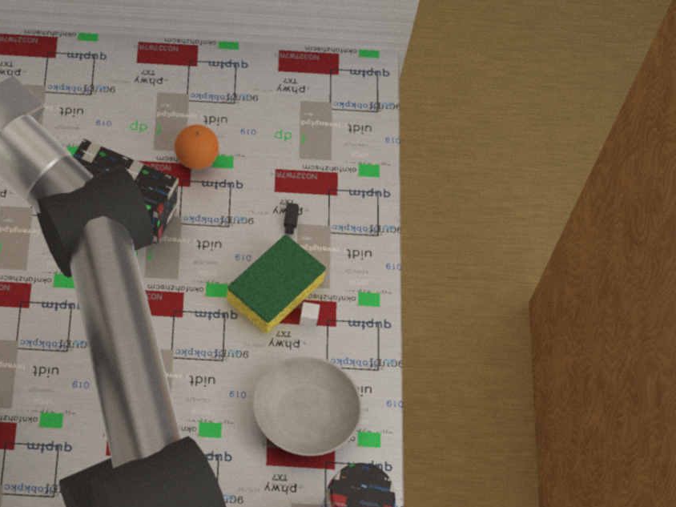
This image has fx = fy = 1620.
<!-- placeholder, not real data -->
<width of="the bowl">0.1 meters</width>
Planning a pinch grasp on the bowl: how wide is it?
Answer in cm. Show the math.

Distance ≈ 203.3 cm
Opposite edges: (253, 406), (362, 406)
Apparent span = 362 - 253 = 109 px
Physical span = distance × apparent span / focal length = 203.3 × 109 / 1620 = 13.7 cm
